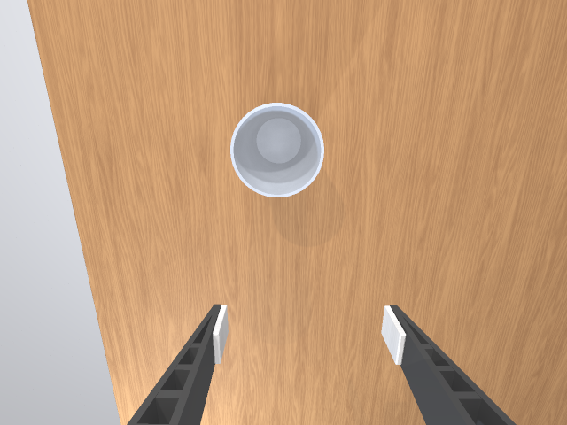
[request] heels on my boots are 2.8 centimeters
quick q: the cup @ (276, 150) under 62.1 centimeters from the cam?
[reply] yes
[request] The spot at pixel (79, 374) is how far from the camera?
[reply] Estimated at 174.2 centimeters.
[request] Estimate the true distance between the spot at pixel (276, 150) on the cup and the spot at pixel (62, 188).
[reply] It comes to 140.6 centimeters.
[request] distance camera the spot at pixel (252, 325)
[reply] The spot at pixel (252, 325) sits about 49 centimeters away.
